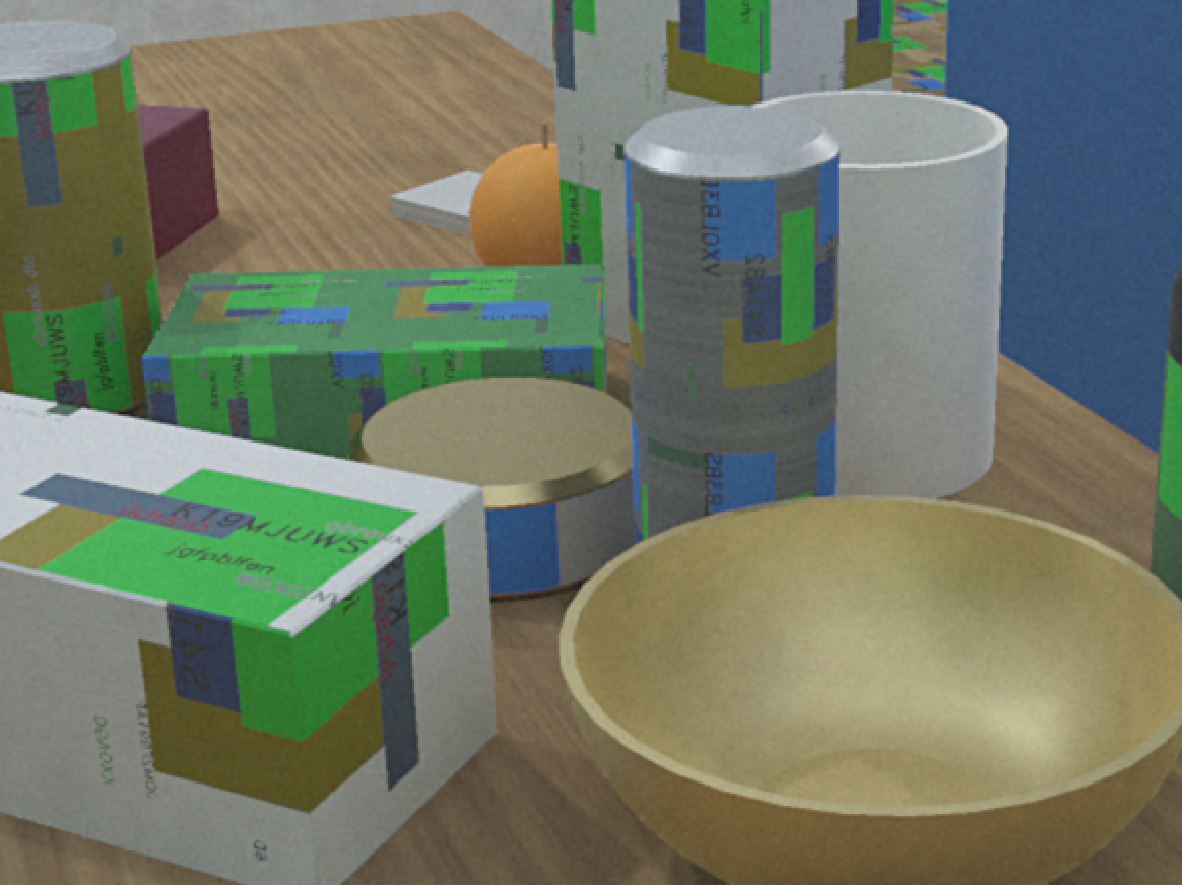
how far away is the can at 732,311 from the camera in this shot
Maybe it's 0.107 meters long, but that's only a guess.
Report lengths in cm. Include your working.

Real size: about 10.0 cm
Edges: (729, 106), (740, 505)
Size in pixels = sqrt((740 - 729)^2 + (505 - 106)^2) = 399 px
Focal length: about 2130 px
Distance from the camera = focal length * real size / size in pixels = 2130 * 10.0 / 399 = 53.4 cm
